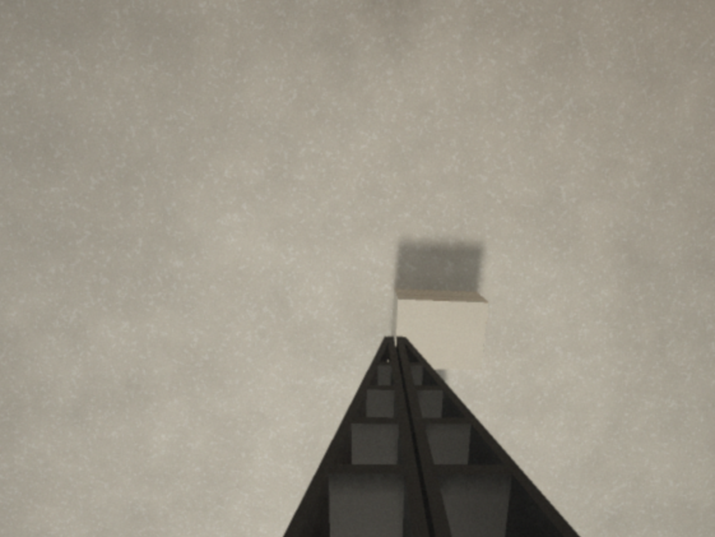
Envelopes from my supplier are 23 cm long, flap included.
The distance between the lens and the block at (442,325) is 26 cm.
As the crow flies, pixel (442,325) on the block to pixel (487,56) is 18 cm.
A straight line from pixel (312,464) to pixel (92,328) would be 19 cm long.
